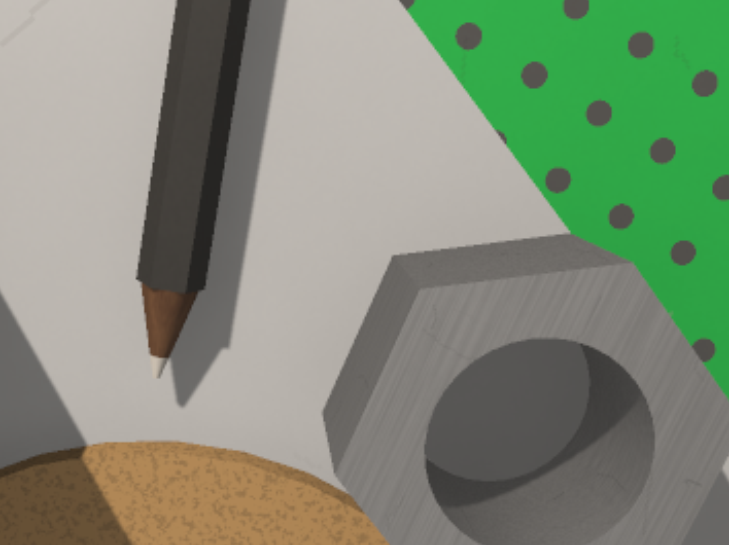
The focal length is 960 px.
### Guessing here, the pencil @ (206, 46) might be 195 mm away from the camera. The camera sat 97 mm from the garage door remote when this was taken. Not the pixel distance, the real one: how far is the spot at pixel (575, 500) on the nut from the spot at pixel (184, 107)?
~65 mm

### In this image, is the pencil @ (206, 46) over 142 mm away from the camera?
nope

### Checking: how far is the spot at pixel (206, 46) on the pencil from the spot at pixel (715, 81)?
~62 mm

